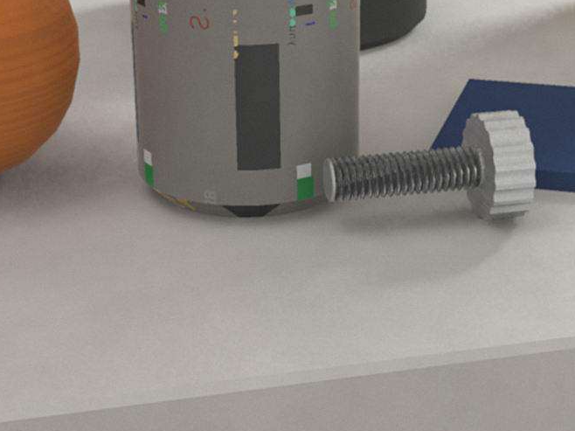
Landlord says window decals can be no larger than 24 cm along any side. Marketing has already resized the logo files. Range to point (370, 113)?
50.2 cm.

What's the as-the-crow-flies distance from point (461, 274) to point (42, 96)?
12.5 cm.

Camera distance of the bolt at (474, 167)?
41.1 cm.

